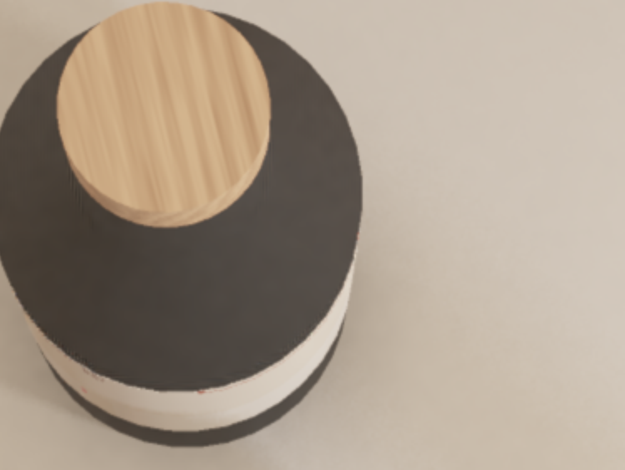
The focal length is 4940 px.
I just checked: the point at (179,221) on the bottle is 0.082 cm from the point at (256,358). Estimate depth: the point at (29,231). 0.771 m
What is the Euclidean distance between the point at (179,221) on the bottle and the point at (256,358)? Roughly 0.082 m. The 0.082 cm figure must have the wrong number or unit.
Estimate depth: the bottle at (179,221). 0.706 m
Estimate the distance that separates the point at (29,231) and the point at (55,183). 0.019 m
